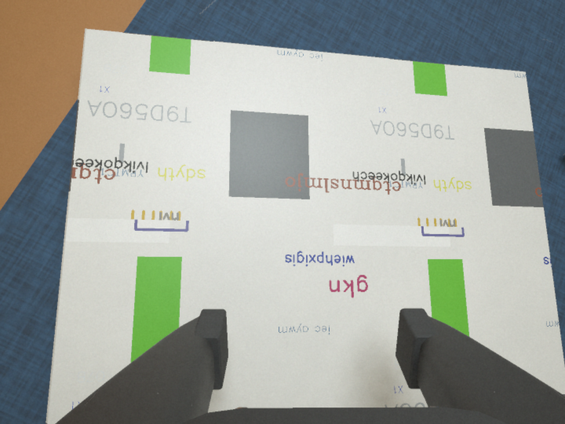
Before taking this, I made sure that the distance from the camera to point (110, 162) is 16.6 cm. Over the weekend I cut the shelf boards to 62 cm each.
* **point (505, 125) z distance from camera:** 20.3 cm
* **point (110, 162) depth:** 16.6 cm
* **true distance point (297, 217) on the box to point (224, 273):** 3.9 cm
